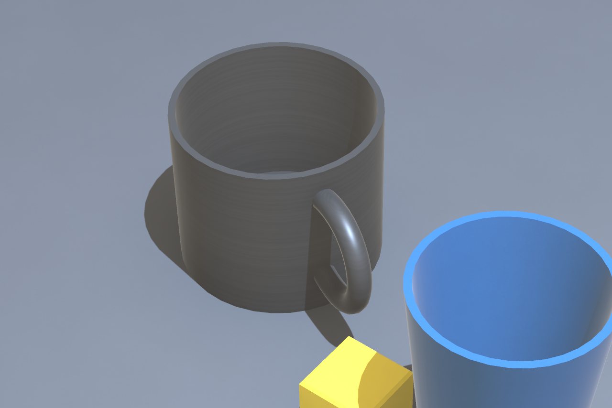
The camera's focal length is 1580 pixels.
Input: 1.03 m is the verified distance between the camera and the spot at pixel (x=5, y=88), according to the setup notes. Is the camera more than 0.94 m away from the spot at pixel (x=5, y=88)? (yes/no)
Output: yes
